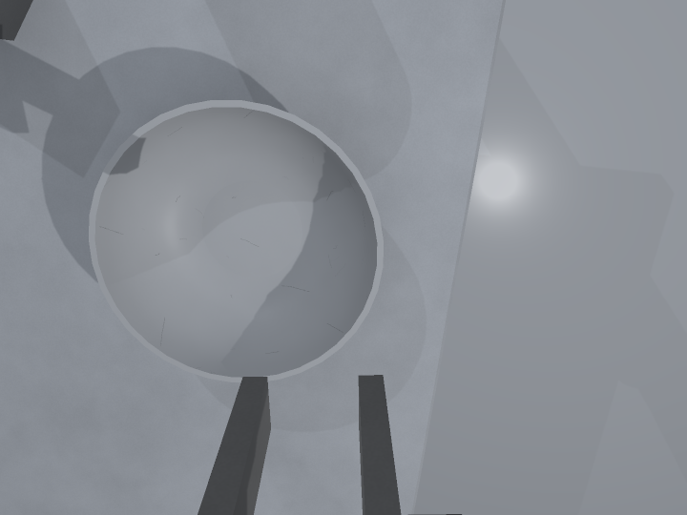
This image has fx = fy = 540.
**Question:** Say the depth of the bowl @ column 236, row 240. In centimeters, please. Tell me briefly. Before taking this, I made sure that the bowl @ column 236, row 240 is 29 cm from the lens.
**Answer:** Using the given value, 29 cm.

